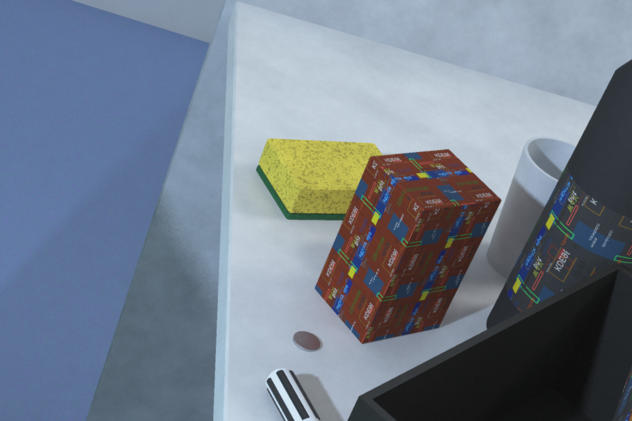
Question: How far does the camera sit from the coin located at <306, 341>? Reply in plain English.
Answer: The distance from the camera to the coin located at <306, 341> is 0.98 m.

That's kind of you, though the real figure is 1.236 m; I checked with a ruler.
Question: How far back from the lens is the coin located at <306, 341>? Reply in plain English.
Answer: Measured from the camera, the coin located at <306, 341> is 1.236 m away.

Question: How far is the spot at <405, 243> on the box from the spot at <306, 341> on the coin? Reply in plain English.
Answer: The straight-line distance between the spot at <405, 243> on the box and the spot at <306, 341> on the coin is 0.13 m.

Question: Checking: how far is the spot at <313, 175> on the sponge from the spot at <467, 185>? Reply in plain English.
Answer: The 3D distance between the spot at <313, 175> on the sponge and the spot at <467, 185> comes to 0.211 m.

